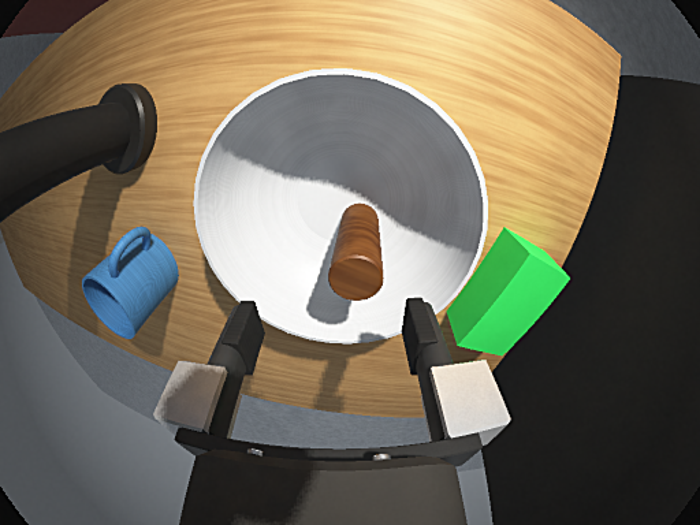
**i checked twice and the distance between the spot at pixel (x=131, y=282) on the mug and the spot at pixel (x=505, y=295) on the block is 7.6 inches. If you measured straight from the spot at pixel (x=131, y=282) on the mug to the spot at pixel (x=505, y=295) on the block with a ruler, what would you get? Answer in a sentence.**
I get 7.6 inches.

